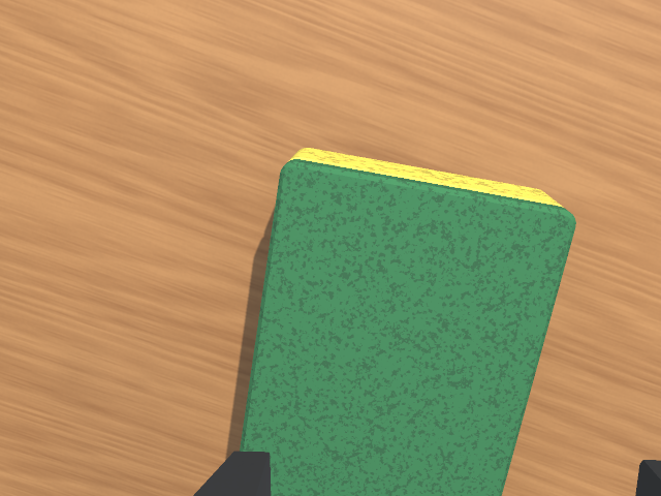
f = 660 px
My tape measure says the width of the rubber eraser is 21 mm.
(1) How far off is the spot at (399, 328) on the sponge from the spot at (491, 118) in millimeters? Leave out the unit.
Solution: 57
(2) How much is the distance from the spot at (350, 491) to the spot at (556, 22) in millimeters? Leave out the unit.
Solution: 122
